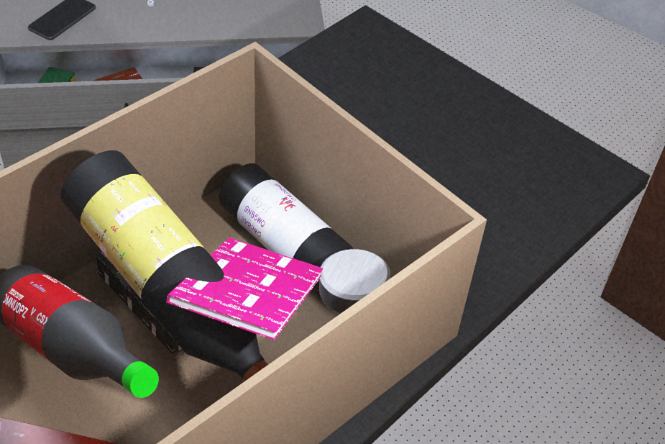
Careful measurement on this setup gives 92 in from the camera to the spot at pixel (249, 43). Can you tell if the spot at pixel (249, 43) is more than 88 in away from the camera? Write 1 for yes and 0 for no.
1
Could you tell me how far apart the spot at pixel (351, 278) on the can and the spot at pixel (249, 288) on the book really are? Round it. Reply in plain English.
Straight-line distance, the spot at pixel (351, 278) on the can to the spot at pixel (249, 288) on the book: 8 in.
